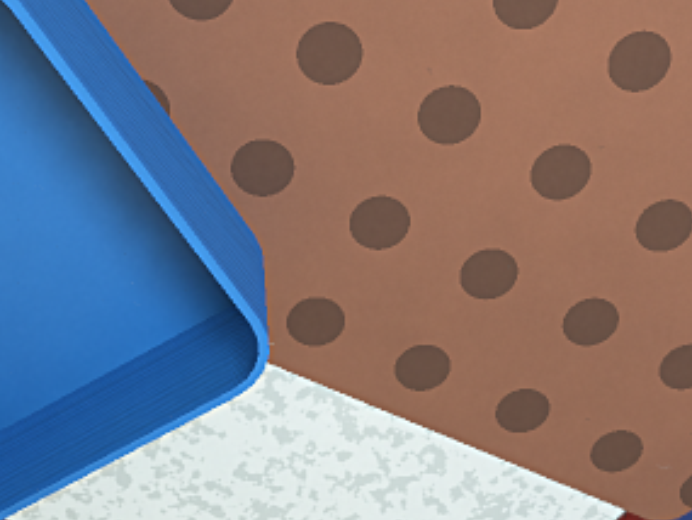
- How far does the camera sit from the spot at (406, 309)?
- Somewhere near 18.2 inches.
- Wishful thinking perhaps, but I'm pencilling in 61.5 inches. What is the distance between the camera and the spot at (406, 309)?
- I'd say 18.2 inches.
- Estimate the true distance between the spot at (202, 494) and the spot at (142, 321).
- About 3.2 inches, straight-line.
